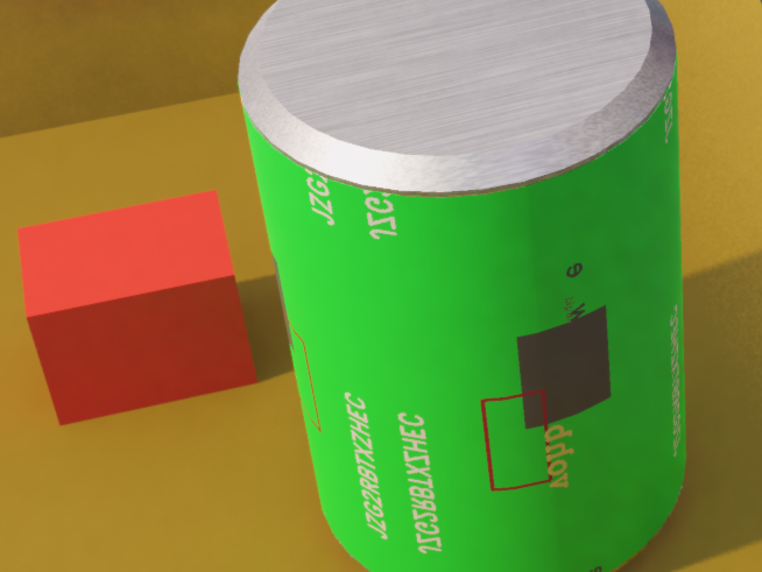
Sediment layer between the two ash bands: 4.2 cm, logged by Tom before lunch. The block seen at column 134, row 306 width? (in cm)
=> Approximately 4.1 cm.
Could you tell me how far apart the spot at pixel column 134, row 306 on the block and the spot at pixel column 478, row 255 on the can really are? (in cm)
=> Approximately 11.8 cm.
